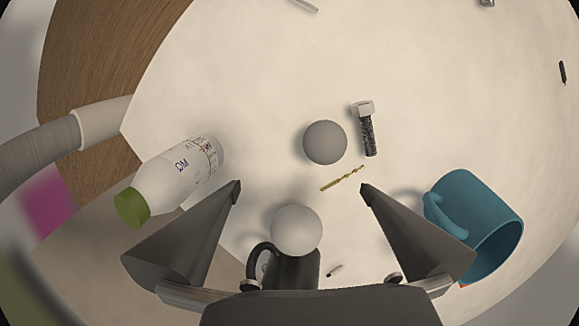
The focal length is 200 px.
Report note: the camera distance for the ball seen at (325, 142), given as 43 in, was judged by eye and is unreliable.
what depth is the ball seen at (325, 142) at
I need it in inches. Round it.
6
